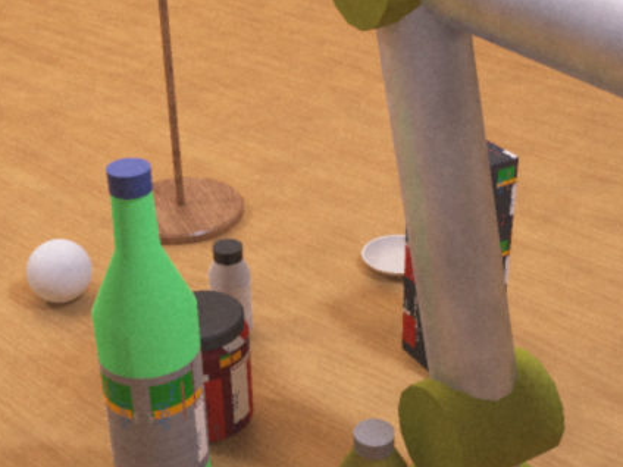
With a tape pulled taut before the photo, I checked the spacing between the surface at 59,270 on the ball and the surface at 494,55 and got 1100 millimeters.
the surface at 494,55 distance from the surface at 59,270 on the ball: 1100 millimeters
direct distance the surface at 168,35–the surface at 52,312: 376 millimeters
